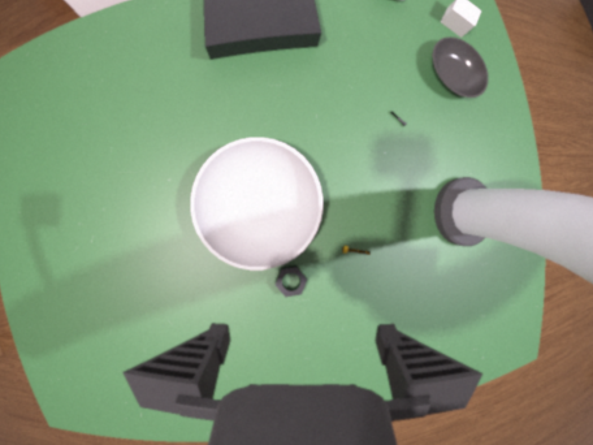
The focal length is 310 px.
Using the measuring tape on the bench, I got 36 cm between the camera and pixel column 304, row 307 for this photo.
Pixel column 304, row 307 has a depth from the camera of 36 cm.
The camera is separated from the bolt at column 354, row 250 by 35.4 cm.
